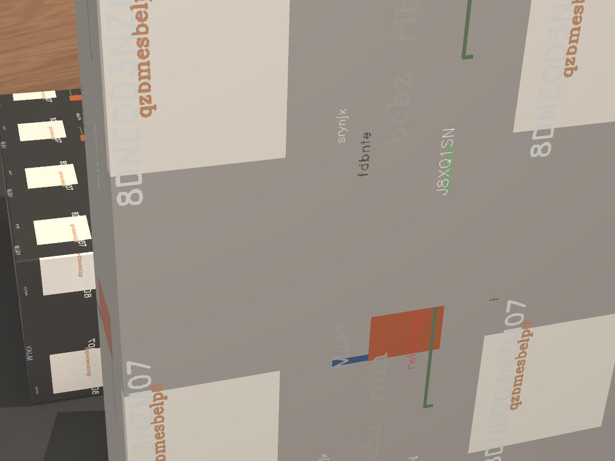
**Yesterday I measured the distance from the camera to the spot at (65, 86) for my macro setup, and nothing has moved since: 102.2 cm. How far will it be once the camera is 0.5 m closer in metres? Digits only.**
0.522

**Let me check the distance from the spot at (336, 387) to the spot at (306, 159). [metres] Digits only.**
0.095

